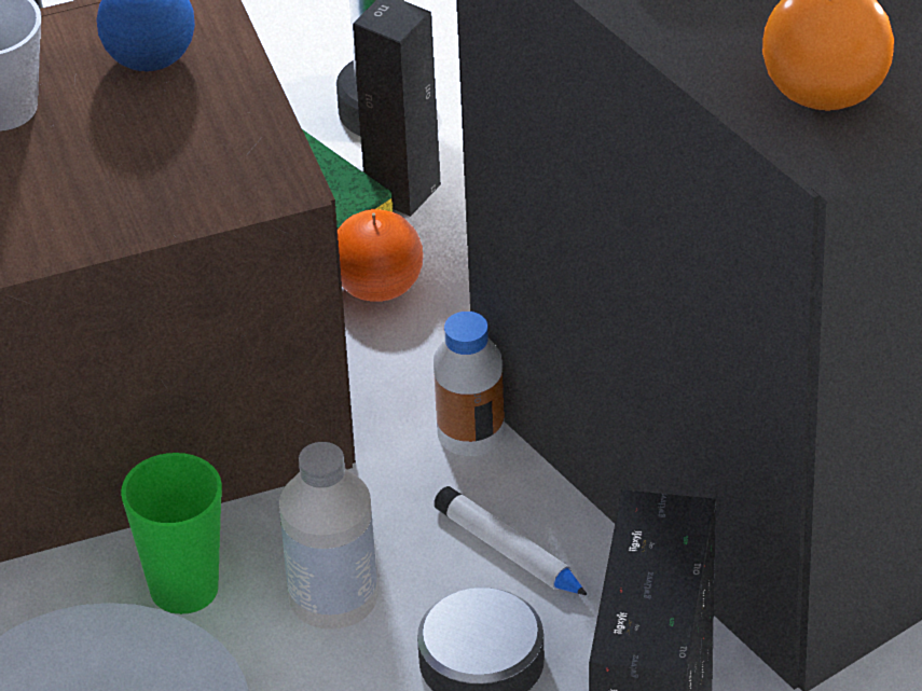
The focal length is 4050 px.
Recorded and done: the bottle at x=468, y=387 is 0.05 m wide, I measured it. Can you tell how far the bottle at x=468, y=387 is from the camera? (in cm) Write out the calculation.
Actual size = 5.0 cm, as given
Edge pixels: (435, 385), (502, 382)
Apparent size = √((502 - 435)² + (385 - 382)²) = 67 px
Distance from the camera = focal length × actual size / apparent size = 4050 × 5.0 / 67 = 302.2 cm
